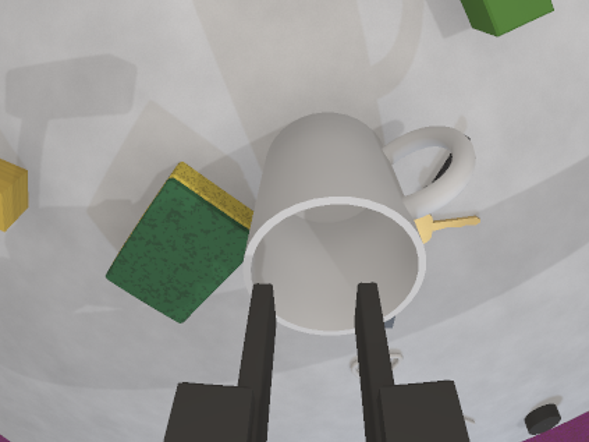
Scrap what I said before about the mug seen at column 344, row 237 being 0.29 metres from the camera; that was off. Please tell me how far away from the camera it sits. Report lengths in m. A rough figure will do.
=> 0.22
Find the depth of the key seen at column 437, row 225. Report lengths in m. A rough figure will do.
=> 0.24
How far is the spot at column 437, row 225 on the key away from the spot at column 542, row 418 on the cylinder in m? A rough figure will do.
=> 0.34
